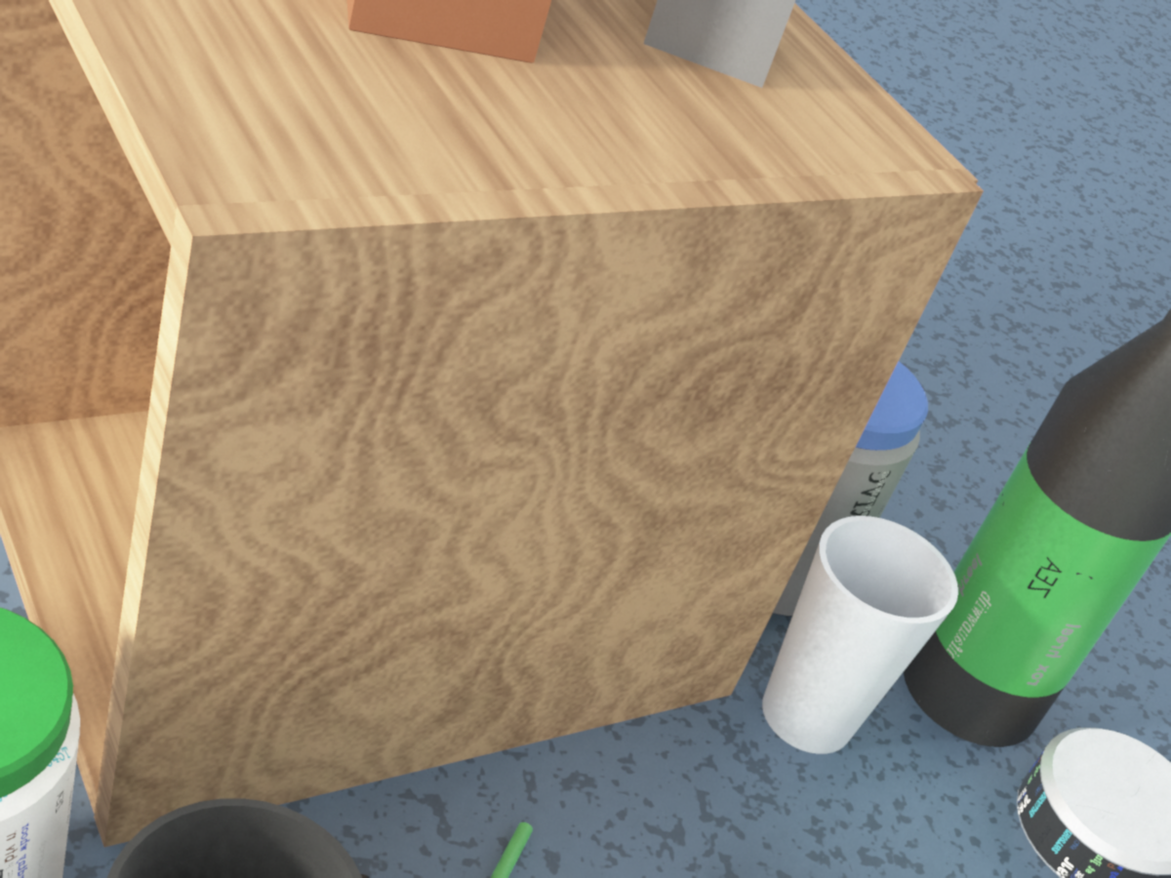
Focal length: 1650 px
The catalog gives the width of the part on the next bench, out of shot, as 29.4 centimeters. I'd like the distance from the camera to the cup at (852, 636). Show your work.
True size ≈ 5.8 cm
Edges: (792, 616), (911, 659)
Size in pixels = √((911 − 792)² + (659 − 616)²) = 127 px
Distance = focal length × true size / size in pixels = 1650 × 5.8 / 127 = 75.4 cm
